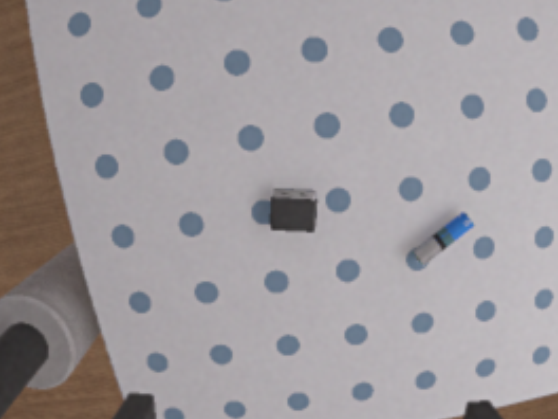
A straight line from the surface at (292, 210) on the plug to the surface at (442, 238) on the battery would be 0.114 metres long.
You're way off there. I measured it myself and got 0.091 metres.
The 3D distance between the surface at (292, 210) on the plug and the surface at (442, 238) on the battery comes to 0.091 metres.
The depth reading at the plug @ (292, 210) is 0.295 metres.
